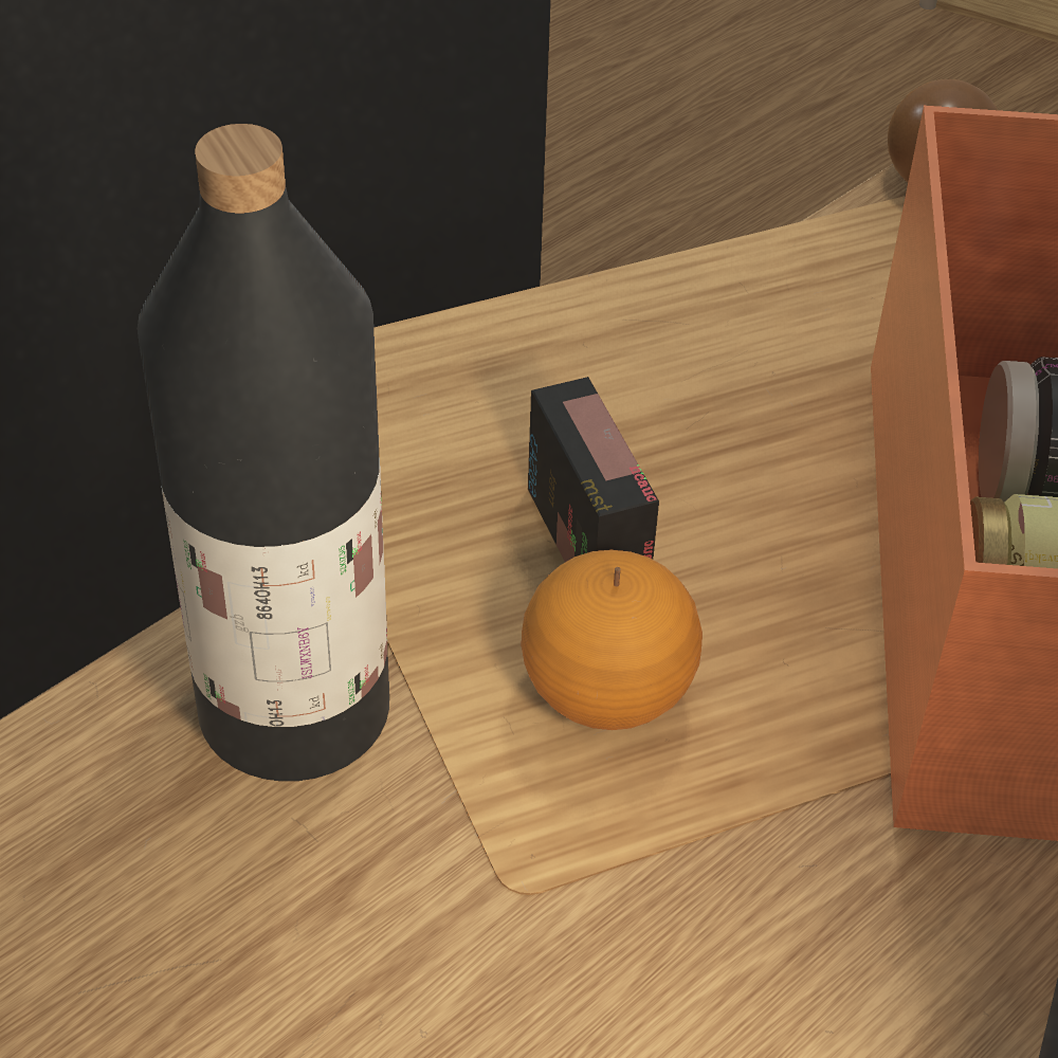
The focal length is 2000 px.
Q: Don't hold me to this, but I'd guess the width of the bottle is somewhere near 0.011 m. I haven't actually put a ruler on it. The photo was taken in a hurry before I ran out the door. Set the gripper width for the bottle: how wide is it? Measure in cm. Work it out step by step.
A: Depth ≈ 77.7 cm
Edge pixels: (157, 457), (378, 447)
Size in the image = √((378 - 157)² + (457 - 447)²) = 221 px
Real size = depth · size in the image / focal length = 77.7 · 221 / 2000 = 8.6 cm
